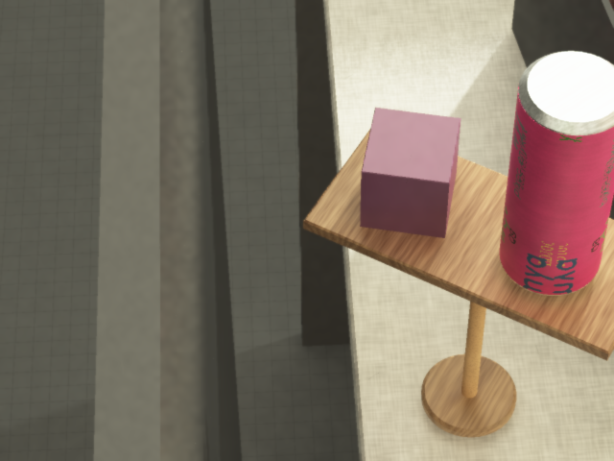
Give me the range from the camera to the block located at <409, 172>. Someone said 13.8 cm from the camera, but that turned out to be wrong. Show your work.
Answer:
Physical size ≈ 4.9 cm
Opposite edges: (363, 166), (455, 178)
Size in pixels = √((455 − 363)² + (178 − 166)²) = 93 px
Focal length ≈ 1870 px
Distance from the camera = focal length × physical size ÷ size in pixels = 1870 × 4.9 ÷ 93 = 98.5 cm
